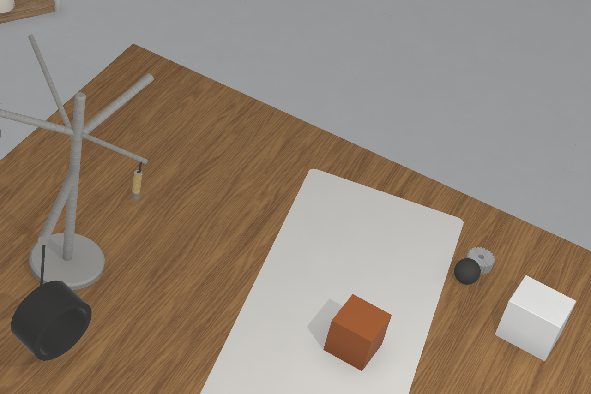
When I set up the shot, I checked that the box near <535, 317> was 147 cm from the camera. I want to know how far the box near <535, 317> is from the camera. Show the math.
Depth ~ 147.0 cm (as stated)
So the depth is 147.0 cm.
